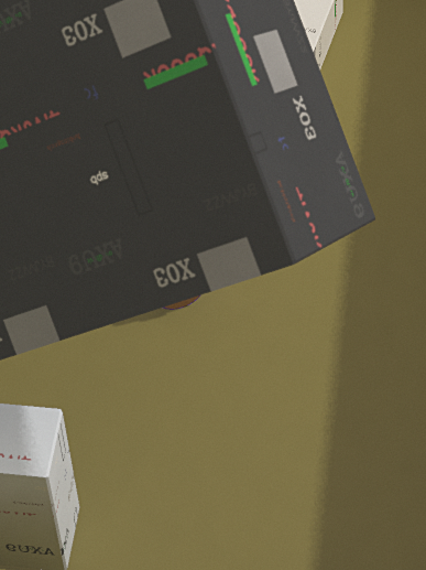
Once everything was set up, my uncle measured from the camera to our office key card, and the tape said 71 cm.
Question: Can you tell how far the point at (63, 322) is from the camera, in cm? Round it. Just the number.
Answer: 55

